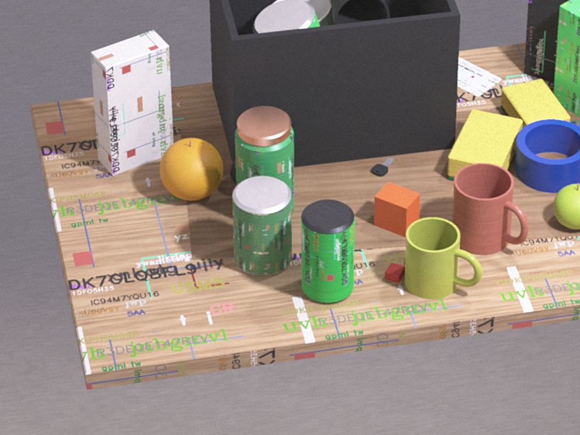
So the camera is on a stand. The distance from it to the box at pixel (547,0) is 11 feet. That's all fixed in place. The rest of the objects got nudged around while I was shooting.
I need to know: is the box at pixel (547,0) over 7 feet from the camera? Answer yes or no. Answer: yes
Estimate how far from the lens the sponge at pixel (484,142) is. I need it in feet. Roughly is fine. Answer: 11
